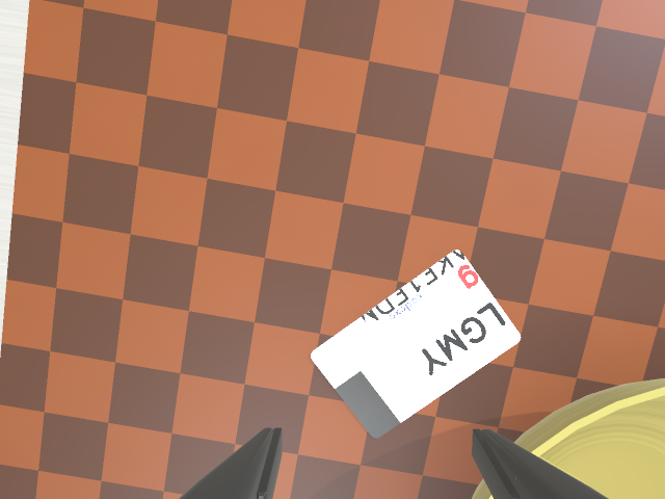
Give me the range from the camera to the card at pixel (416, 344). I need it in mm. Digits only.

214

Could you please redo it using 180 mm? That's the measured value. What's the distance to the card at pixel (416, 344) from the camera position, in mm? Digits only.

180

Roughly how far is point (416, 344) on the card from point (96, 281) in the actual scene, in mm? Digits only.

128

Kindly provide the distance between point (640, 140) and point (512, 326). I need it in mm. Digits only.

84

